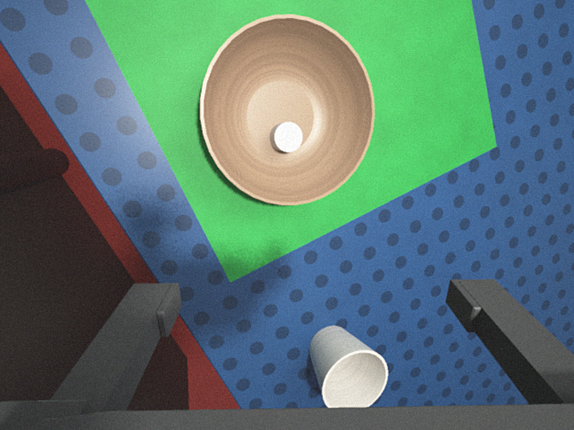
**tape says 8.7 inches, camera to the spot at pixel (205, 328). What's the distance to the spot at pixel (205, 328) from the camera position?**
It's 8.7 inches away.

